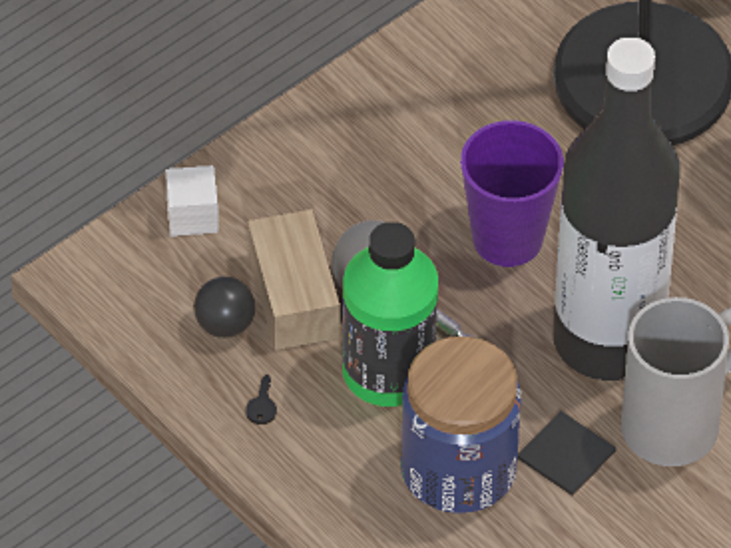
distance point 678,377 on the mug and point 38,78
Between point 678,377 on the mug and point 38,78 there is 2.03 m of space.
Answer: 2.03 m
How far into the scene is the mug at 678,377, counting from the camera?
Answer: 4.58 m
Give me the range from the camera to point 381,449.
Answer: 4.69 m
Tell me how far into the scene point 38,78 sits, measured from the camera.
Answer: 6.48 m
